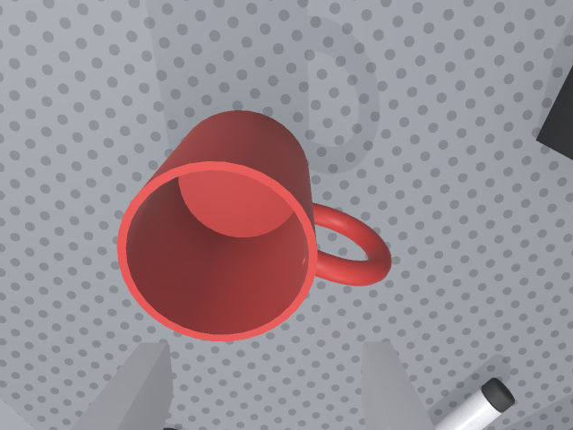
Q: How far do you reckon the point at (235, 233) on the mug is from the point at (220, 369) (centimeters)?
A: 8.9 cm
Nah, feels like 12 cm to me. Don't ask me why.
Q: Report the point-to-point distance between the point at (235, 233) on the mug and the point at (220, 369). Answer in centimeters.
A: 8.9 cm
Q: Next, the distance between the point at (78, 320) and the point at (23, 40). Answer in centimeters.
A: 14.8 cm
